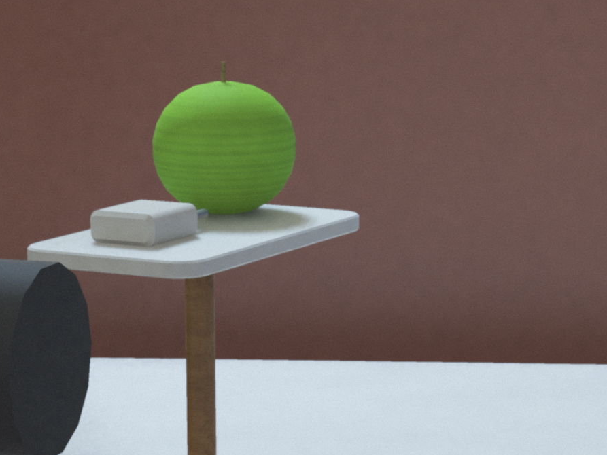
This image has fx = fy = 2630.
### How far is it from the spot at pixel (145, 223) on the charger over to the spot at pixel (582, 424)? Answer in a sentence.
Measured point to point, the spot at pixel (145, 223) on the charger and the spot at pixel (582, 424) are 485 millimeters apart.

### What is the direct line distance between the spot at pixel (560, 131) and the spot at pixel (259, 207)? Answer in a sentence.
A straight line from the spot at pixel (560, 131) to the spot at pixel (259, 207) would be 562 millimeters long.

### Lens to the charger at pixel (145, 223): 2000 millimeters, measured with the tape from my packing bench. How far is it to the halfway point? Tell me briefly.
That comes to 1000 millimeters.

